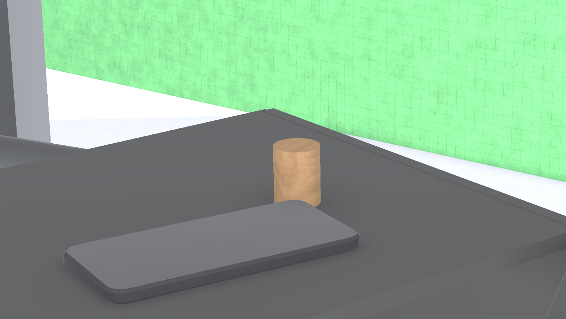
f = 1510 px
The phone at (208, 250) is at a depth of 32.9 inches.
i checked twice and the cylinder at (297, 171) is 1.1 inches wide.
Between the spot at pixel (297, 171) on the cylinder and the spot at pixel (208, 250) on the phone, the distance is 3.9 inches.
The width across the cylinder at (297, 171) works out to 1.1 inches.
